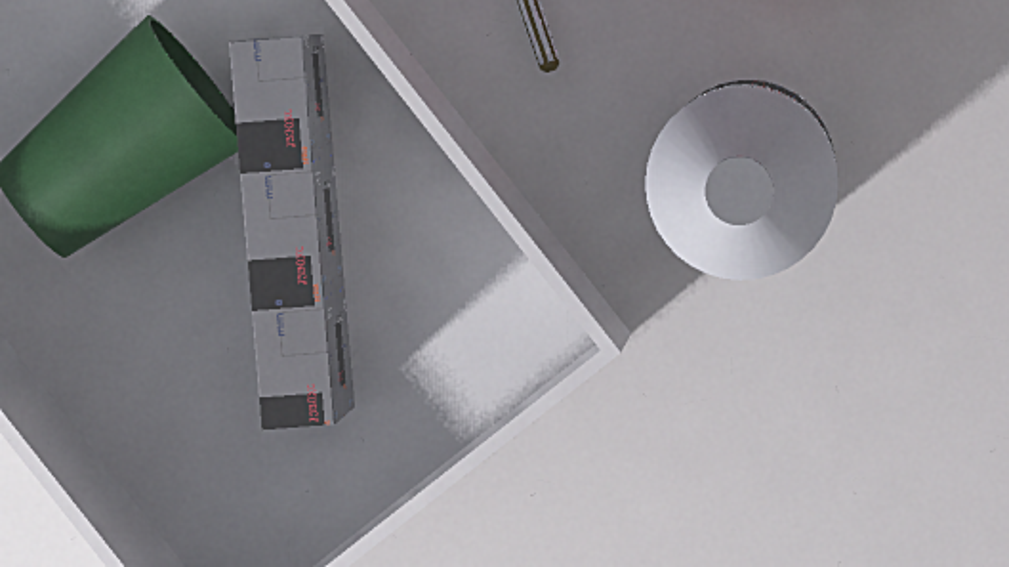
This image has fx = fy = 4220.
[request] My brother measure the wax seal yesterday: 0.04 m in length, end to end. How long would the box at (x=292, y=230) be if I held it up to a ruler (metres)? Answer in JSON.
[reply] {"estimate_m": 0.19}
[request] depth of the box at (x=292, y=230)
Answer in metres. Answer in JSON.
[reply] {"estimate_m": 2.06}
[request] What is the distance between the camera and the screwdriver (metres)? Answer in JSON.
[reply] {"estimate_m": 2.14}
